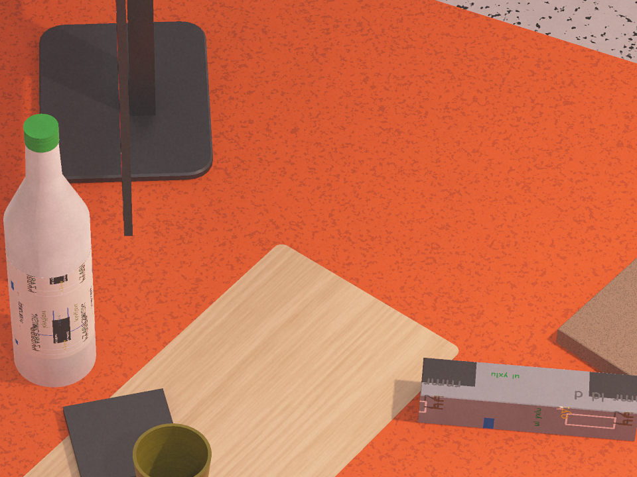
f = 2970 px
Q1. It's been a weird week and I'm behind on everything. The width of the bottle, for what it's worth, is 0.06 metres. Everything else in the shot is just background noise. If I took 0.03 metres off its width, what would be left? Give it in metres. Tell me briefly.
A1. That comes to 0.03 metres.

